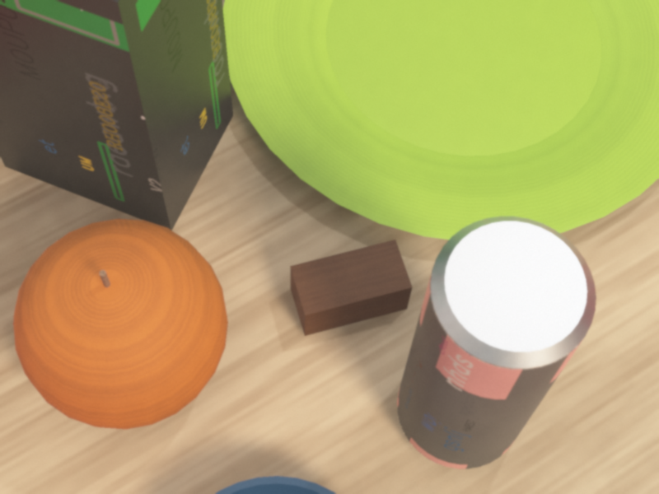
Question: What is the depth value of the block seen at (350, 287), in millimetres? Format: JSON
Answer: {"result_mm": 457}

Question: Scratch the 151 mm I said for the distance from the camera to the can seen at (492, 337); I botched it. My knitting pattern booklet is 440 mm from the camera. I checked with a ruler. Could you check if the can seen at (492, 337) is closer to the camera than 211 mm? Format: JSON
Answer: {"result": false}

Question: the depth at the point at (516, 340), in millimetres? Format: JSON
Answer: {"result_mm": 331}

